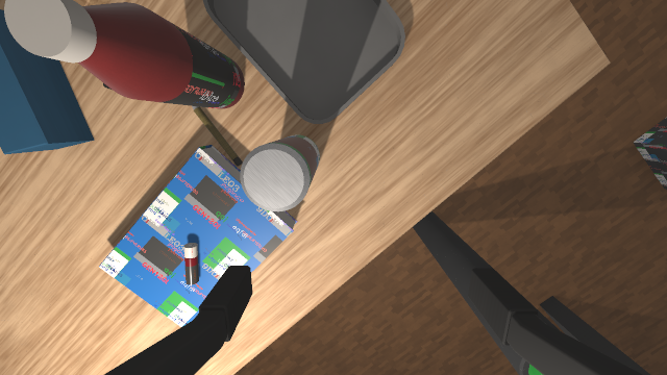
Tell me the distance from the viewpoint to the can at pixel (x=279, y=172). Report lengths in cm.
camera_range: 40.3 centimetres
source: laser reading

40.3 centimetres.

